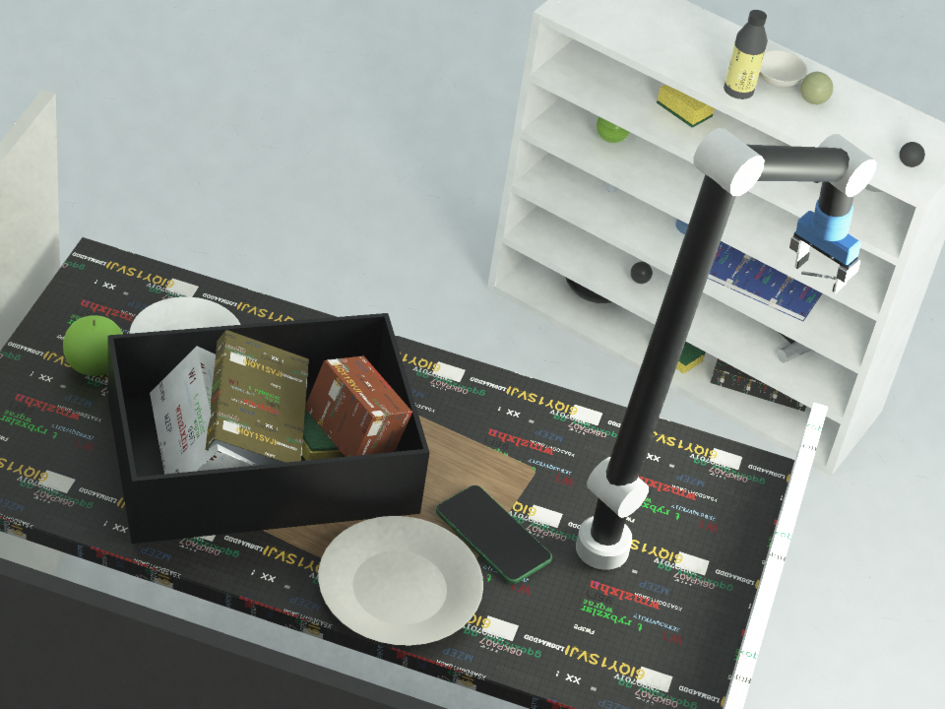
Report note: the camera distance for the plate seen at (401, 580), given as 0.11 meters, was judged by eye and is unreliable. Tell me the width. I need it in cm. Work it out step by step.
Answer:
Depth ~ 268.8 cm
Edges: (319, 580), (482, 580)
Span in pixels = 482 - 319 = 163 px
Focal length ~ 2110 px
Physical span = depth * span in pixels / focal length = 268.8 * 163 / 2110 = 20.8 cm
